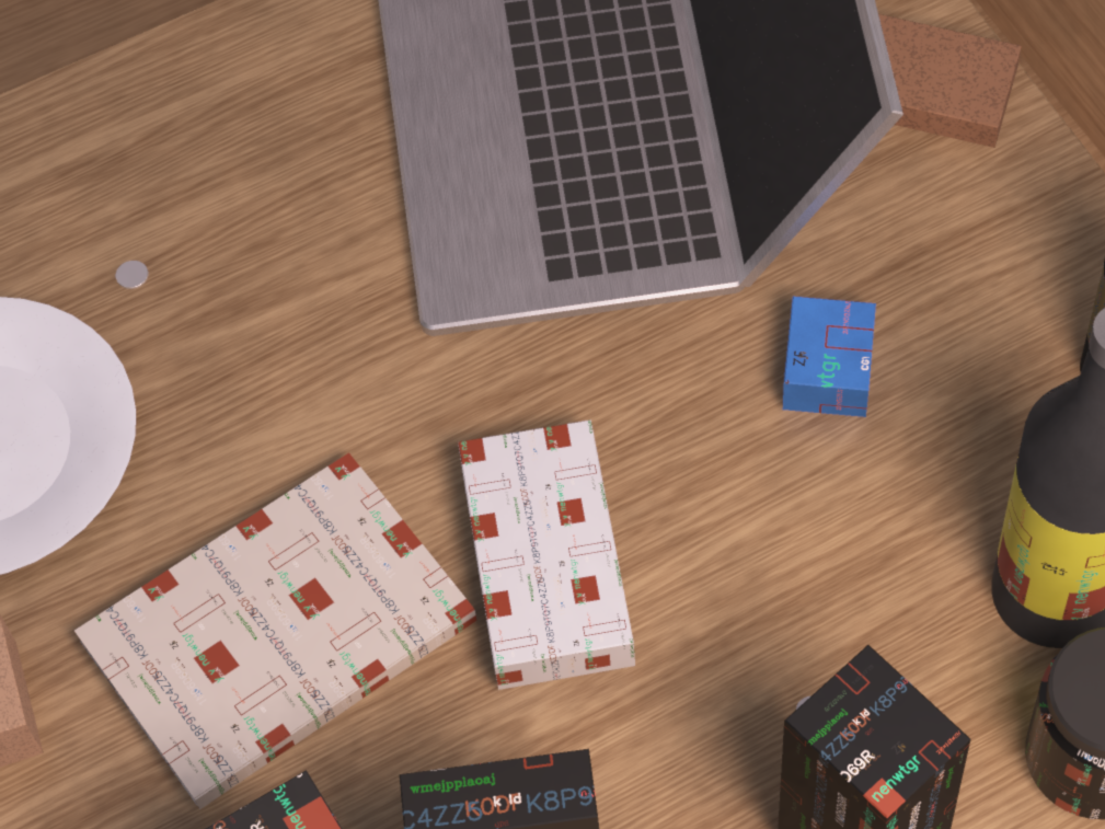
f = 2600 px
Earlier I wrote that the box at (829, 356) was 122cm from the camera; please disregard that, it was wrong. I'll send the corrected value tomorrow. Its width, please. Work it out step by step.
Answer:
Distance ~ 159.4 cm
Endpoints: (787, 353), (870, 360)
Apparent size = sqrt((870 - 787)**2 + (360 - 353)**2) = 83 px
Real size = distance * apparent size / focal length = 159.4 * 83 / 2600 = 5.1 cm
